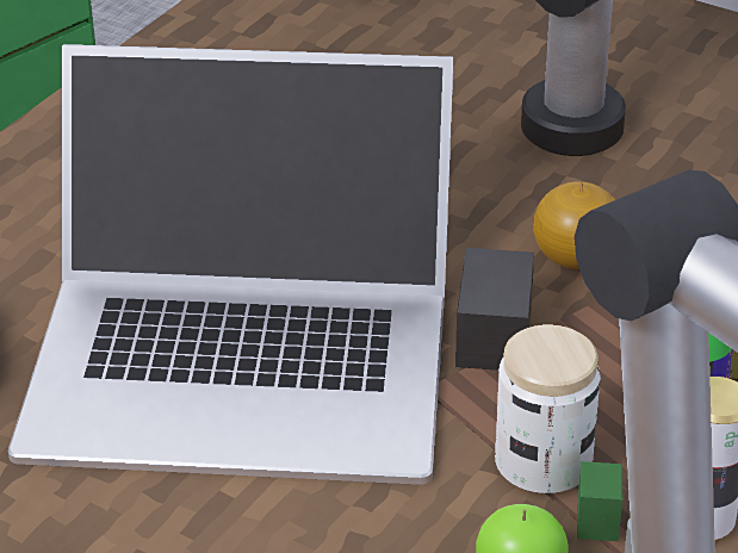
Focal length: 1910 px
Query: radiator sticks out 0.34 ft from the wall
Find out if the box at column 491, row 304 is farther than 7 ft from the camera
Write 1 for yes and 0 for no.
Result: 0
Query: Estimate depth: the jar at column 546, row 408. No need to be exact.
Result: ~5 ft.
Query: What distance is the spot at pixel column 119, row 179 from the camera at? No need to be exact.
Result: ~6 ft.
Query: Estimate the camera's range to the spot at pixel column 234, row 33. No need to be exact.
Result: ~7 ft.
